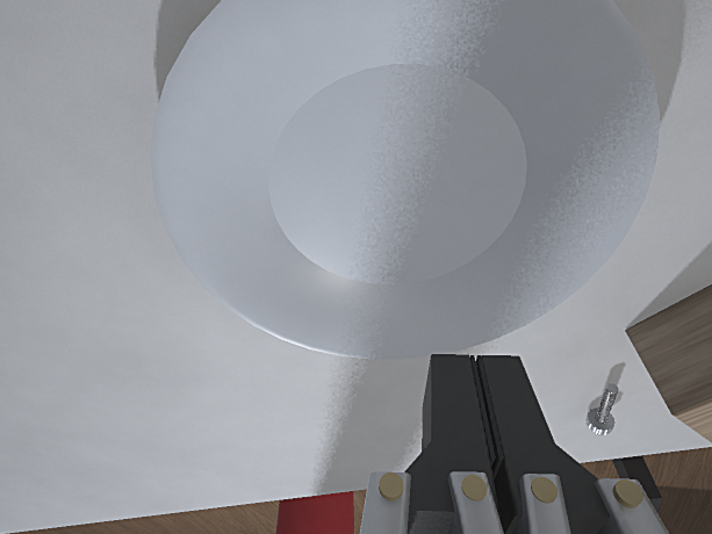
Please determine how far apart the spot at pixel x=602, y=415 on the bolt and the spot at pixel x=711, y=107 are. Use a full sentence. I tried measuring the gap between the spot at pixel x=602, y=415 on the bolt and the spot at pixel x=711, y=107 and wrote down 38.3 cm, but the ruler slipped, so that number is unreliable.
The straight-line distance between the spot at pixel x=602, y=415 on the bolt and the spot at pixel x=711, y=107 is 17.5 cm.
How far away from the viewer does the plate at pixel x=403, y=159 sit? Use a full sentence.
The distance between the lens and the plate at pixel x=403, y=159 is 16 cm.
